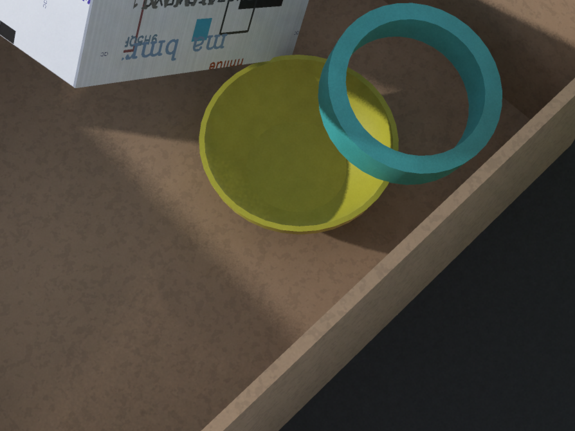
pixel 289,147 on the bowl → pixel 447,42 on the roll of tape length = 4.2in
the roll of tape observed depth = 20.6in
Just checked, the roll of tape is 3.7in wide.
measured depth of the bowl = 22in
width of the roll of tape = 3.7in
